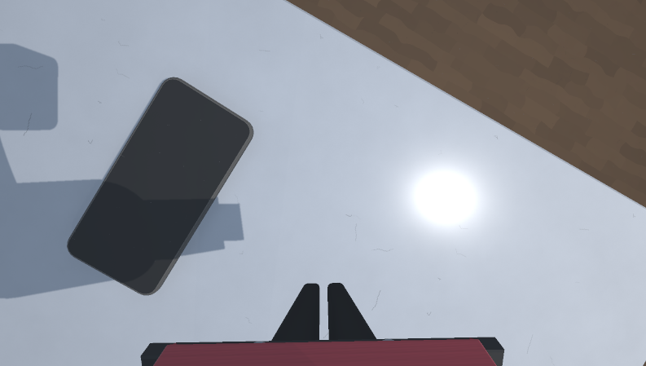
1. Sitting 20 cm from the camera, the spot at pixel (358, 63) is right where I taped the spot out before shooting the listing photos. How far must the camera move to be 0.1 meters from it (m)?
0.1 meters.
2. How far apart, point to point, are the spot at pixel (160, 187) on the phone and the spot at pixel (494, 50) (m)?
Roughly 0.728 meters.
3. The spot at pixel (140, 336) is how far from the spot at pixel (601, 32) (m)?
Roughly 0.956 meters.
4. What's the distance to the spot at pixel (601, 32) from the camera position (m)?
Roughly 0.696 meters.
